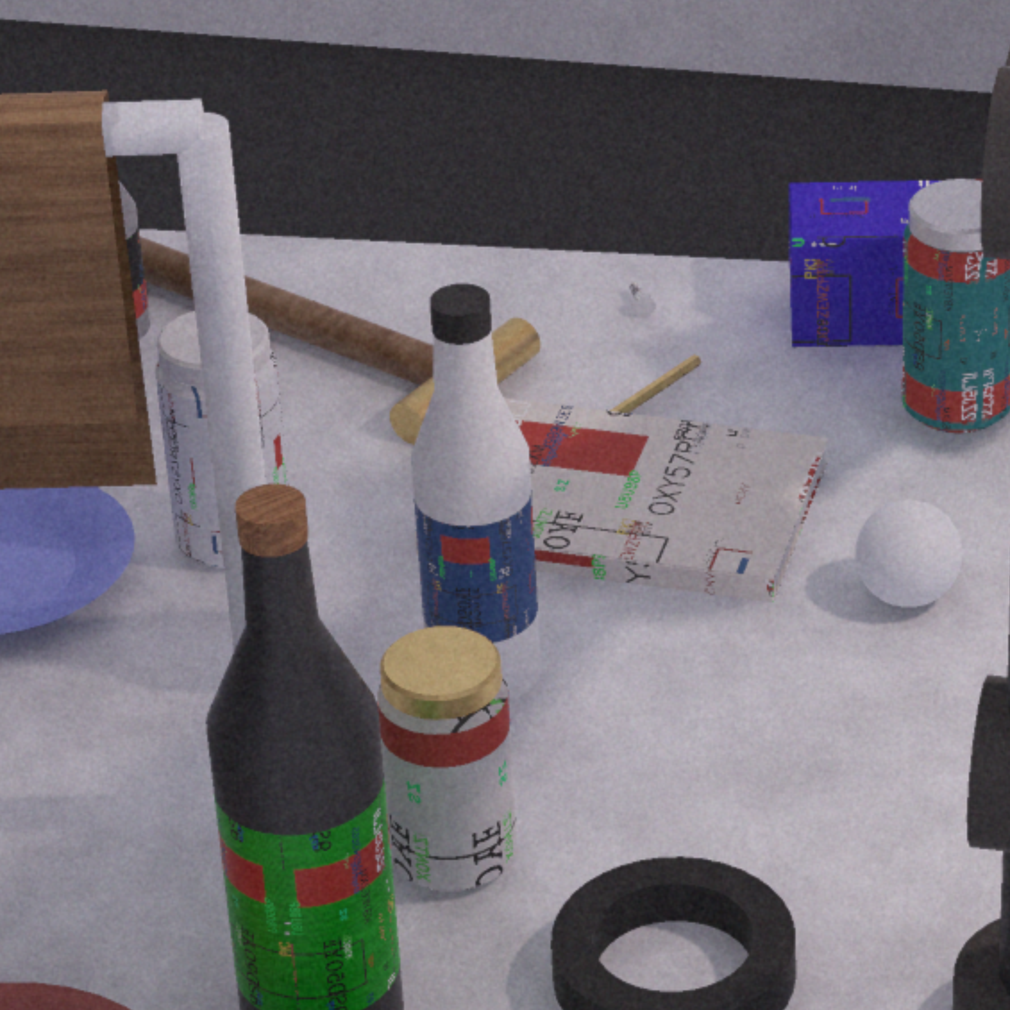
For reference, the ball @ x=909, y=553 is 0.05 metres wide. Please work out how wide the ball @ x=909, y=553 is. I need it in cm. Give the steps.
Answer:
True size = 5.0 cm (your figure)
Answer: 5.0 cm
